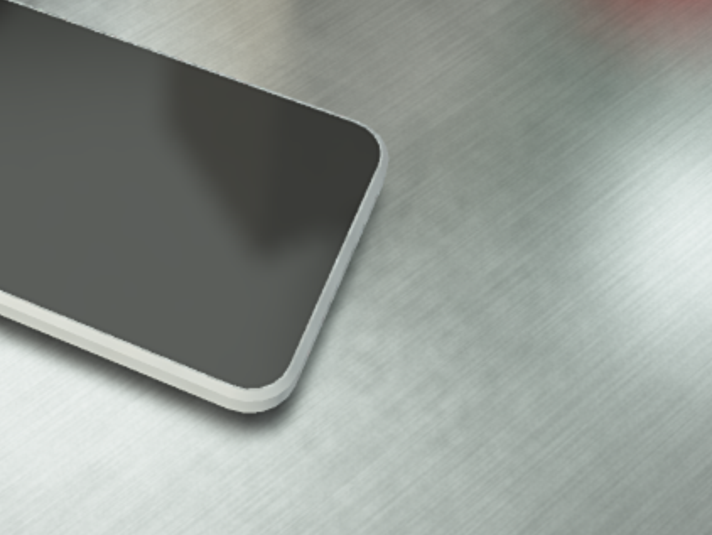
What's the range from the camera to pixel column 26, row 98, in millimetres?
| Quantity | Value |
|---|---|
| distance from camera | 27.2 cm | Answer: 272 millimetres
